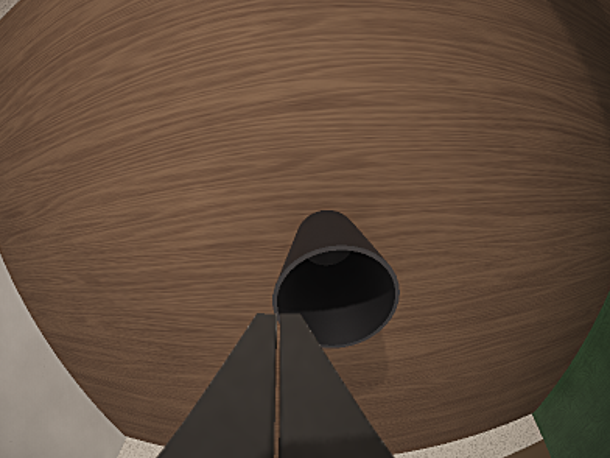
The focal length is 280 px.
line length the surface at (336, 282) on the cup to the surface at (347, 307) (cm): 3.4
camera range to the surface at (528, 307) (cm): 31.3
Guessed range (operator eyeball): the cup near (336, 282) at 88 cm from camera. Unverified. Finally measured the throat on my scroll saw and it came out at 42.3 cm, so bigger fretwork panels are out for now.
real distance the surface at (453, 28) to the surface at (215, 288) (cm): 36.5
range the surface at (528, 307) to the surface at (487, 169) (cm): 23.8
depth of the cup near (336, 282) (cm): 25.2
